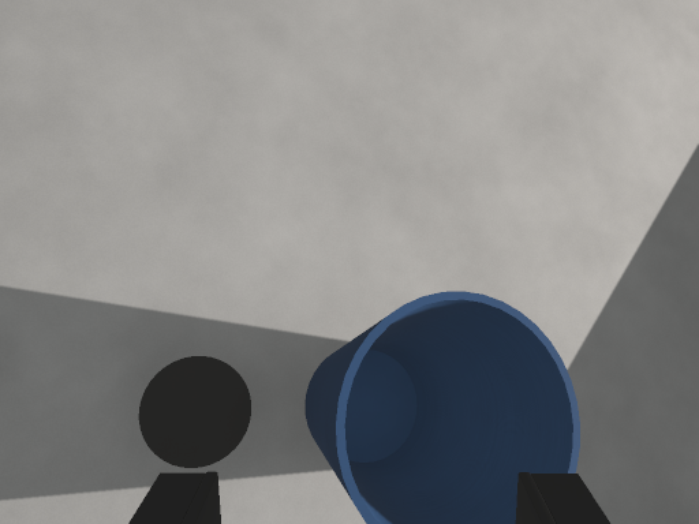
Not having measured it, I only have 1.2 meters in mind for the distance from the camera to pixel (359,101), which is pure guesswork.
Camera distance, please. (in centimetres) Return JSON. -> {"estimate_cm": 32.2}
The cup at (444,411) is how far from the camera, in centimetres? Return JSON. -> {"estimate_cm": 26.8}
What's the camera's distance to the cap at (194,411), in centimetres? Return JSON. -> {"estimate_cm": 24}
